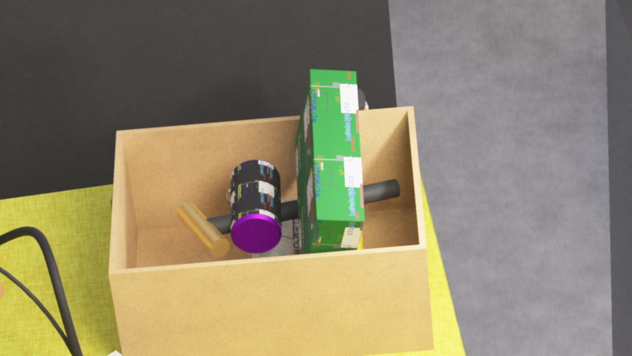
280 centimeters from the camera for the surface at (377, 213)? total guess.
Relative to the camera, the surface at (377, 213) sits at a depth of 364 centimeters.
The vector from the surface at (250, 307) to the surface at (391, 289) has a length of 18 centimeters.
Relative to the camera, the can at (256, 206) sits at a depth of 340 centimeters.
